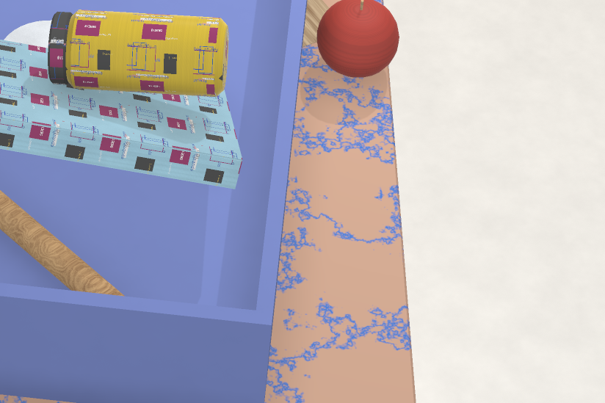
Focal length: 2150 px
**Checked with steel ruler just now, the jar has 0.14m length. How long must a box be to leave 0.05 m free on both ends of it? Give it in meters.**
0.24 m

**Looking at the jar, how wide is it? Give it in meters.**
0.06 m

